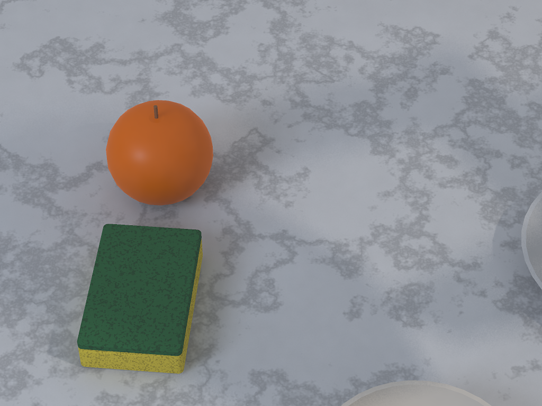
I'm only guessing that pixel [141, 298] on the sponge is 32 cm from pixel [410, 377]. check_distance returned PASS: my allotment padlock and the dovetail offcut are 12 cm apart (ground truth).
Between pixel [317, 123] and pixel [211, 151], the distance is 10.6 cm.
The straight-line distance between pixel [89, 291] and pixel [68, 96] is 21 cm.
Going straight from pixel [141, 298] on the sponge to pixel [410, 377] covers 17.6 cm.
